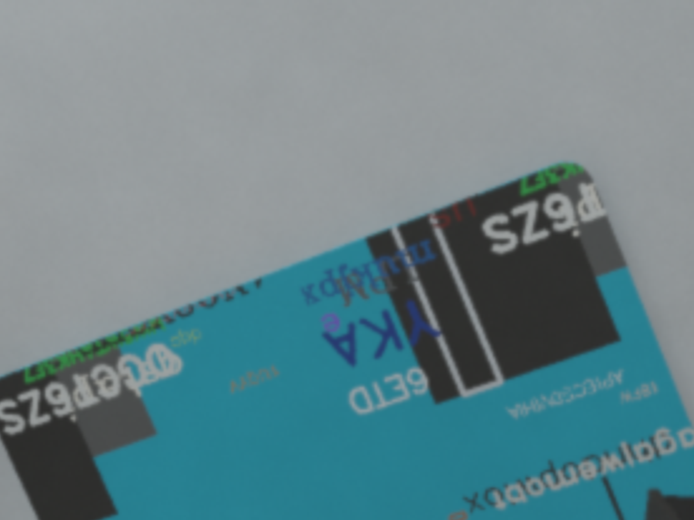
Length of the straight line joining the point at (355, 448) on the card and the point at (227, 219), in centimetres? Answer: 3.4
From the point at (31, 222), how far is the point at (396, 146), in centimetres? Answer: 4.9
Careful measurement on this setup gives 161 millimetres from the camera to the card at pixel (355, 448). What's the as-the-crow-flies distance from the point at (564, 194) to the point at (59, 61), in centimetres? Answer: 6.6
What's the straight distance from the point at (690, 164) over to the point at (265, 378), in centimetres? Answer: 6
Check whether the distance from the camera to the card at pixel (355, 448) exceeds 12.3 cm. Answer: Yes.
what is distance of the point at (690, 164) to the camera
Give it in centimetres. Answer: 15
